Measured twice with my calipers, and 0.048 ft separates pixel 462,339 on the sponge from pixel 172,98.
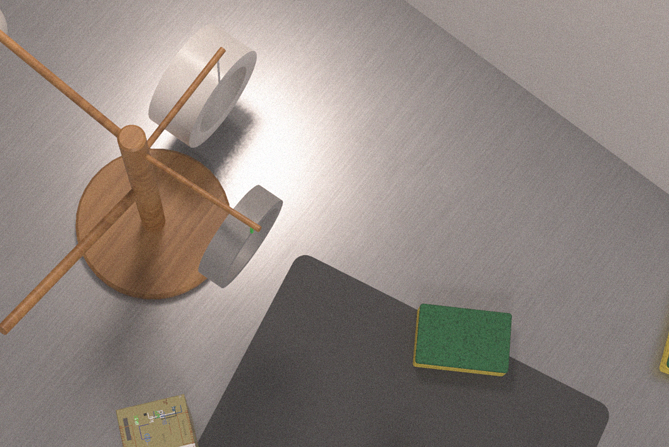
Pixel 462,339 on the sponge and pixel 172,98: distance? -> That 0.048 ft doesn't fit this picture. I'd estimate 1.2 ft.
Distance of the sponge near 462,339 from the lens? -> Roughly 4.2 ft.
